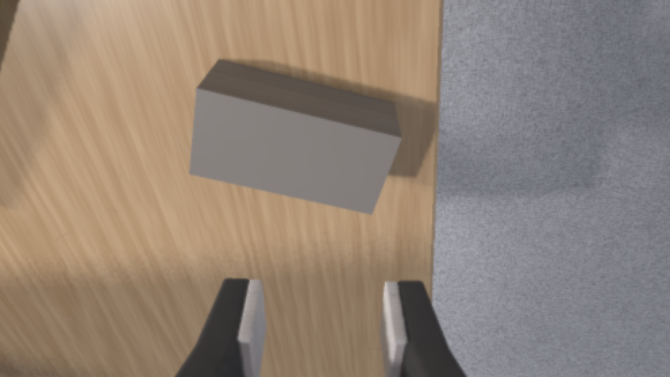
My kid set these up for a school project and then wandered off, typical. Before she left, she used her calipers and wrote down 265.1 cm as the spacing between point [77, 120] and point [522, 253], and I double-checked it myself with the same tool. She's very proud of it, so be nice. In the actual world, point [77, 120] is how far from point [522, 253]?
265.1 cm.
